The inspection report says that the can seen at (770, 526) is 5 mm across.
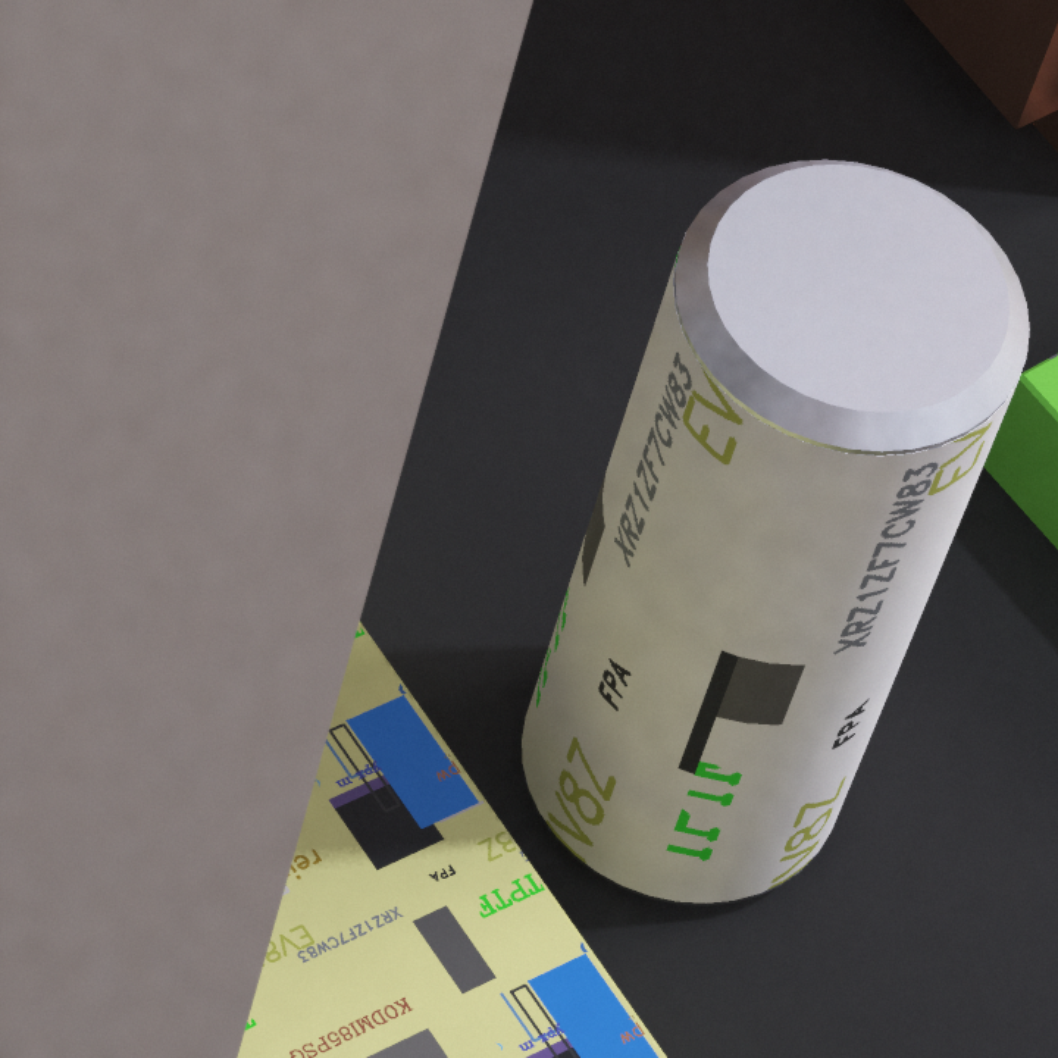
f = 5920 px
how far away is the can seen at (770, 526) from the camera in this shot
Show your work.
5 mm can't be right, so I'll go by the picture.
True size ≈ 5.2 cm
Edge pixels: (606, 475), (929, 592)
Size in pixels = √((929 − 606)² + (592 − 475)²) = 344 px
Depth = focal length × true size ÷ size in pixels = 5920 × 5.2 ÷ 344 = 89.5 cm
